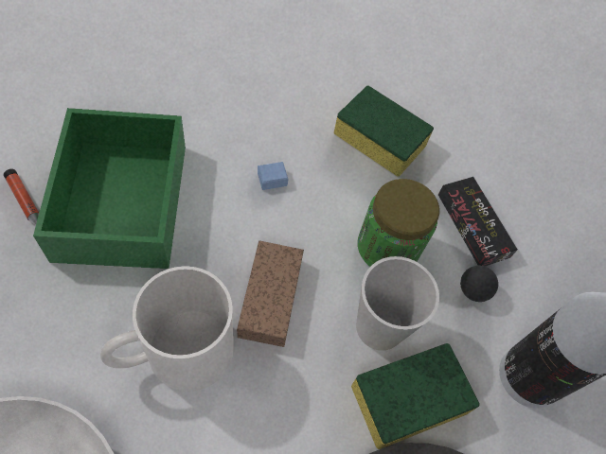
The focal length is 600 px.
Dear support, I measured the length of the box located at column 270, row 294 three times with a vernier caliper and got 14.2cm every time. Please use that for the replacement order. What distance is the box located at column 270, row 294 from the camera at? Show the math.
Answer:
Real size ≈ 14.2 cm, as given
Edge pixels: (259, 342), (279, 245)
Size in the image = sqrt((279 - 259)^2 + (342 - 245)^2) = 99 px
Distance = focal length * real size / size in the image = 600 * 14.2 / 99 = 86.1 cm
